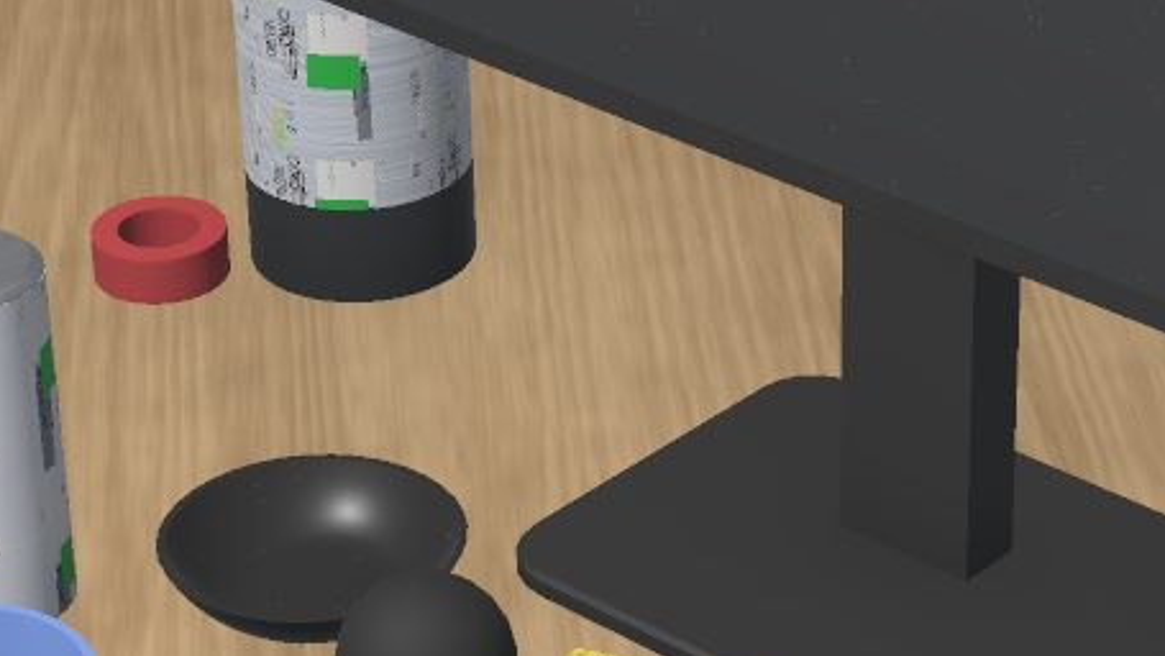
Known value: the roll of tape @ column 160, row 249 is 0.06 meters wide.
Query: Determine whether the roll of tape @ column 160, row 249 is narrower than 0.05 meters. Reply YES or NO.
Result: NO
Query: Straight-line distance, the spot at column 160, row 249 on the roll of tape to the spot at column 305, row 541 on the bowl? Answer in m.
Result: 0.23 meters
